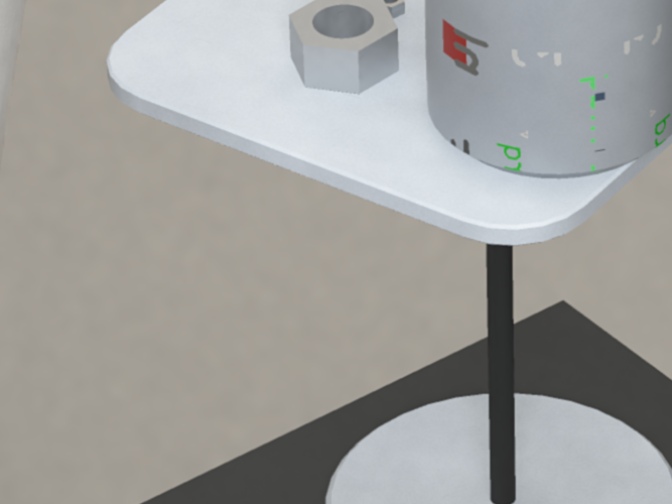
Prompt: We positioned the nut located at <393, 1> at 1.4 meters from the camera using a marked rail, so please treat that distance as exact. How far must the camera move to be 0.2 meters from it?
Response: 1.2 meters

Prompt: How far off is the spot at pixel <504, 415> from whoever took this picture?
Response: 1.5 meters

